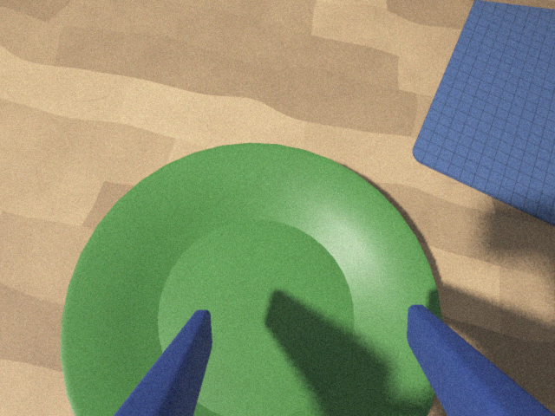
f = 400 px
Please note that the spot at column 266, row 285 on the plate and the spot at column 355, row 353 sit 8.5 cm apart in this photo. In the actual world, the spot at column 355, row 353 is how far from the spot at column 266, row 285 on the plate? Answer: The distance from the spot at column 266, row 285 on the plate to the spot at column 355, row 353 is 8.5 cm.
